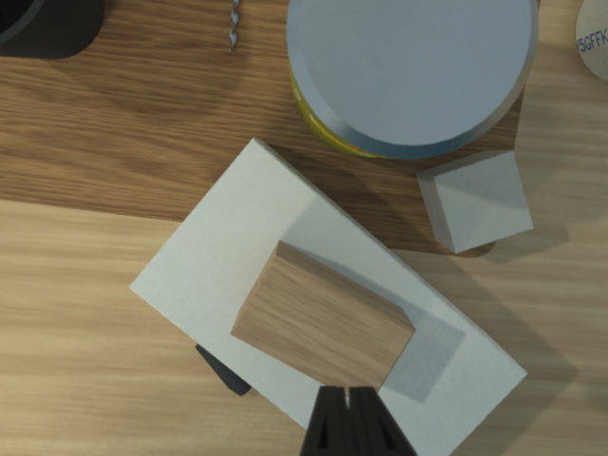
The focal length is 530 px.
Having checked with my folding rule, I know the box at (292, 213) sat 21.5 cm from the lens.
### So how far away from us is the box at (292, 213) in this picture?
21.5 cm

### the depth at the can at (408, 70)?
15.2 cm

